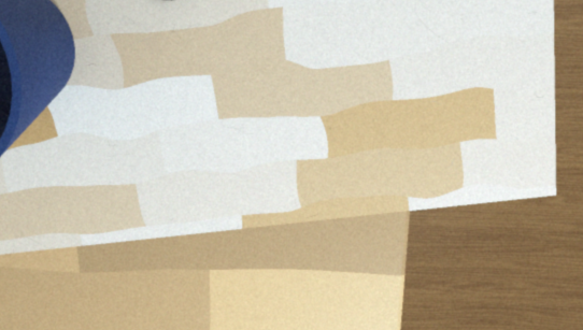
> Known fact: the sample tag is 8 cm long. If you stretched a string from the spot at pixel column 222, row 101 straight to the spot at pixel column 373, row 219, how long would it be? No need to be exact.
~9 cm
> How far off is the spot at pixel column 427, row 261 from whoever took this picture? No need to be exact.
~132 cm
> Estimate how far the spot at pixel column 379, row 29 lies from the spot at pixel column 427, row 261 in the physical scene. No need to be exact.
~106 cm
